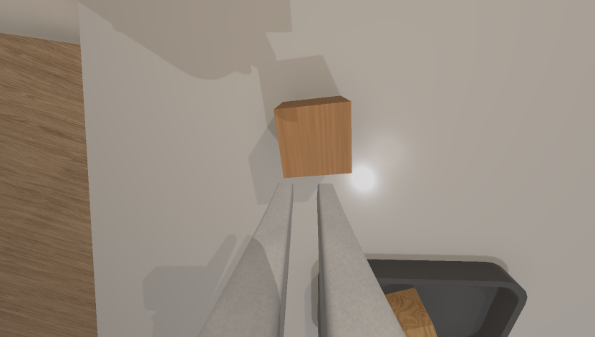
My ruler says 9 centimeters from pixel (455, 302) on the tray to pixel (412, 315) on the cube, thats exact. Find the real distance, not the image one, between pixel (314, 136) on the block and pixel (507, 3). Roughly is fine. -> 20 centimeters
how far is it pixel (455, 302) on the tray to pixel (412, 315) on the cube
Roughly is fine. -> 9 centimeters
